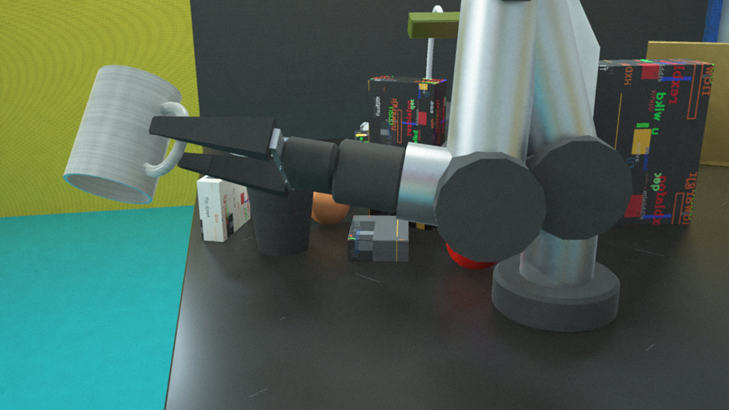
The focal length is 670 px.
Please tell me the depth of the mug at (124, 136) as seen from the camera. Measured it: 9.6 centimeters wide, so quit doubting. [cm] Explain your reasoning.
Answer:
Physical size: about 9.6 cm (given)
Edges: (82, 120), (182, 153)
Size in pixels = sqrt((182 - 82)^2 + (153 - 120)^2) = 105 px
Depth = focal length * physical size / size in pixels = 670 * 9.6 / 105 = 61.3 cm
